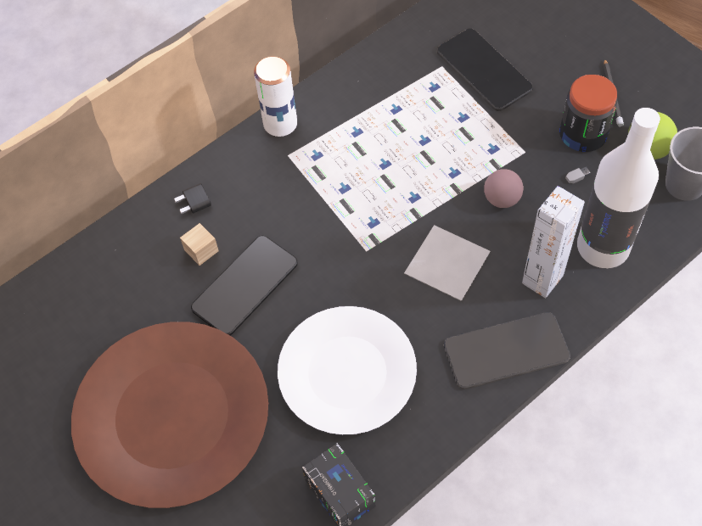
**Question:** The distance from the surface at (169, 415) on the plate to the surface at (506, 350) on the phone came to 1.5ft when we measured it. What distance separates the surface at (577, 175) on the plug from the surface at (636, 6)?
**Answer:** approximately 1.2ft

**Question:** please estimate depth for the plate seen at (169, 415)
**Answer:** approximately 4.5ft

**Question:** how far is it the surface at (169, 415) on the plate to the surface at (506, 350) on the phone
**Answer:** 1.5ft

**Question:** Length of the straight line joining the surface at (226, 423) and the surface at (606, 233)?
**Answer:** approximately 1.9ft

